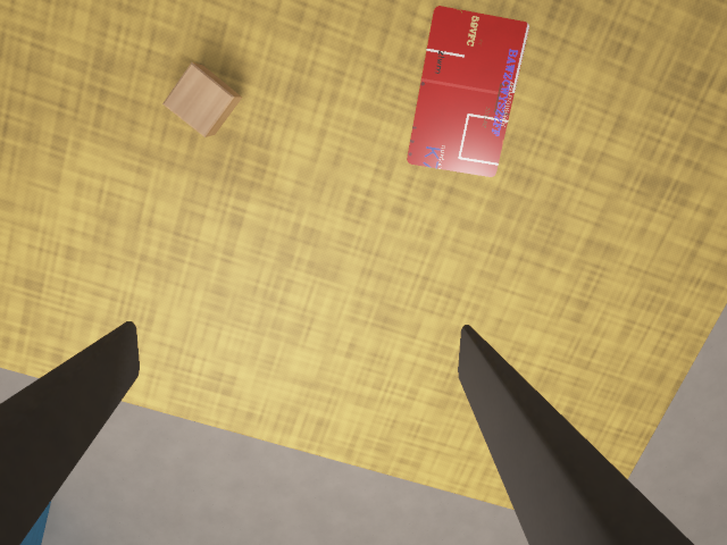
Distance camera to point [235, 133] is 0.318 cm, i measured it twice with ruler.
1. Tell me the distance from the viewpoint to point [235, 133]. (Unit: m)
I think there's been a mix-up: it looks like 0.318m, not 0.318 cm.
